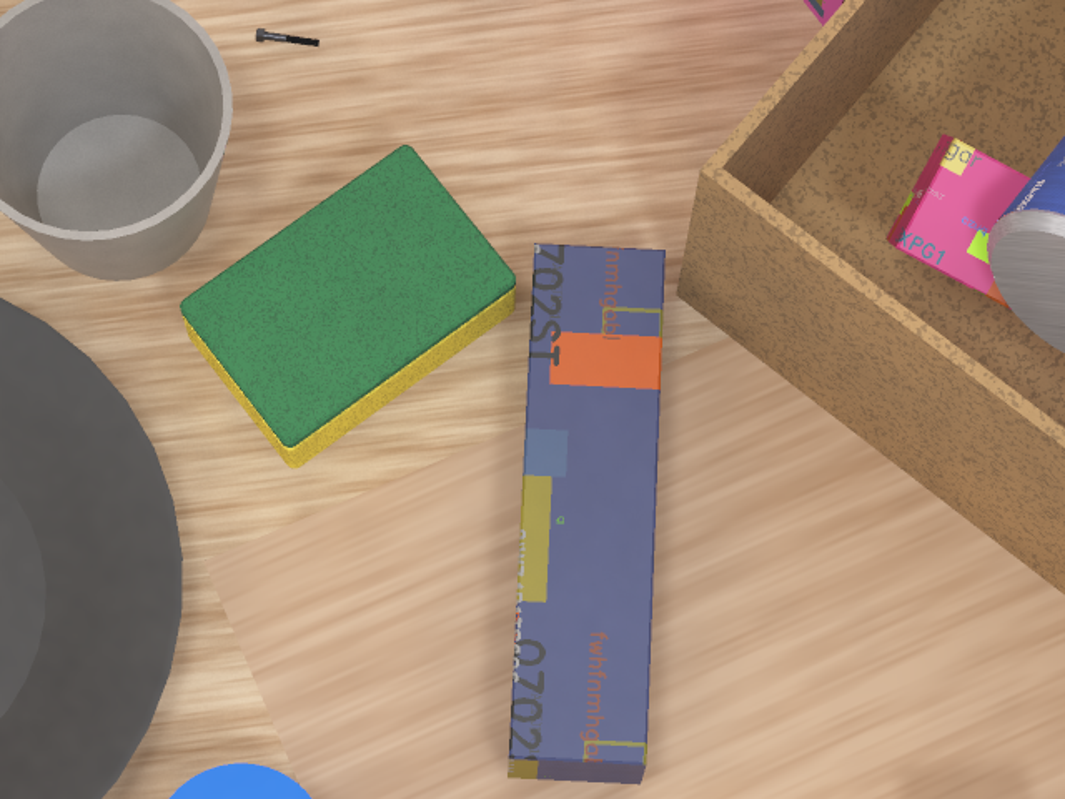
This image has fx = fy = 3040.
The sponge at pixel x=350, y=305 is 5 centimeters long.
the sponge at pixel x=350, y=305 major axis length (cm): 5
